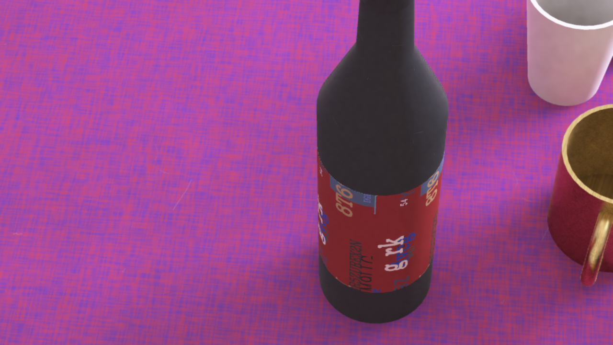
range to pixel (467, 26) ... 112.8 centimeters
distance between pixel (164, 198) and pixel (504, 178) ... 24 centimeters
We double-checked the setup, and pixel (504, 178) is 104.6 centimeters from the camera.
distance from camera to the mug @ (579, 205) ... 95.7 centimeters
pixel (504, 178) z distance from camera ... 104.6 centimeters
